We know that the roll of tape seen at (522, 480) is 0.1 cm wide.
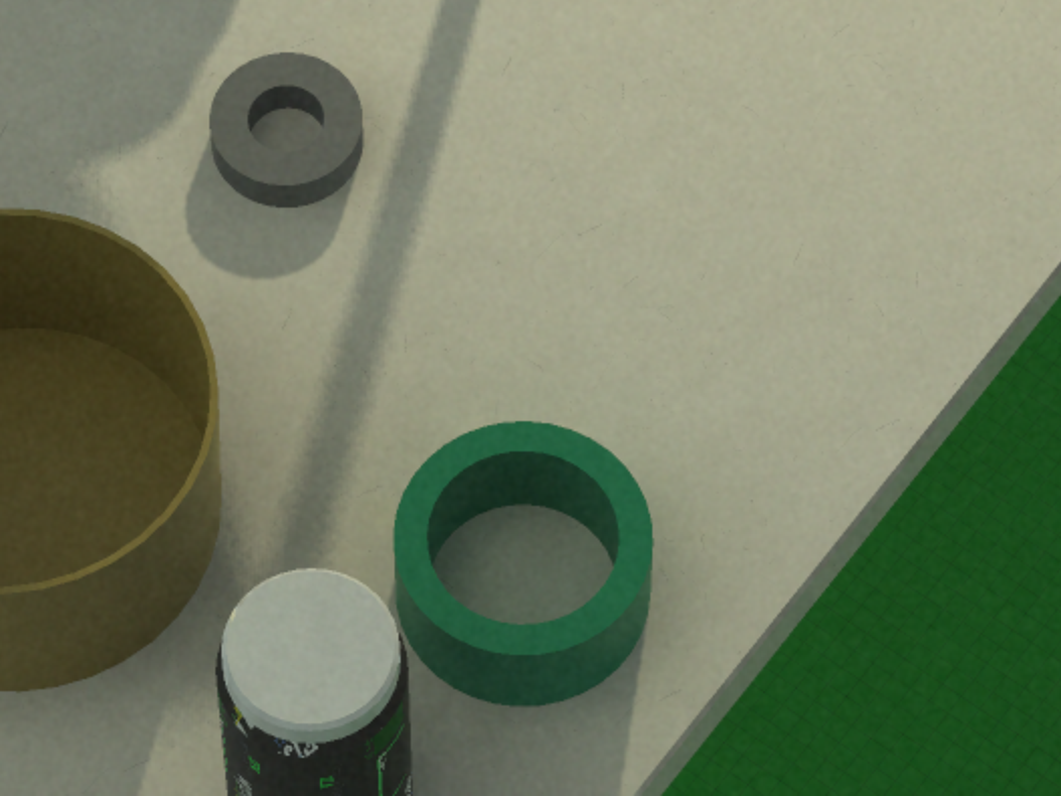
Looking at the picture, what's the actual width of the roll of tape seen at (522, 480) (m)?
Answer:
0.1 cm can't be right. It looks like about 0.1 m.
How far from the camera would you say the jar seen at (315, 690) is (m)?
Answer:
2.3 m
